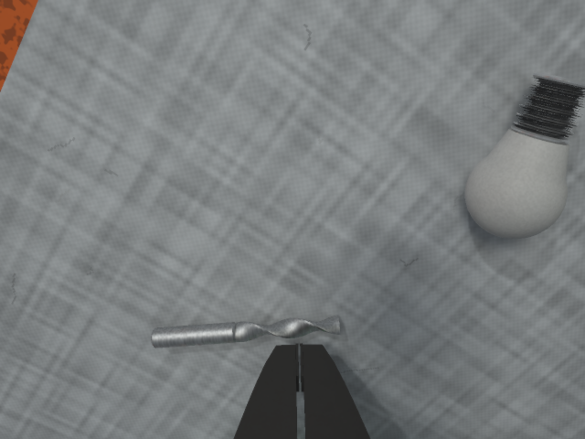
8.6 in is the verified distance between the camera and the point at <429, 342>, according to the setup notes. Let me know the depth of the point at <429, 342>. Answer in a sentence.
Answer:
The point at <429, 342> has a depth from the camera of 8.6 in.
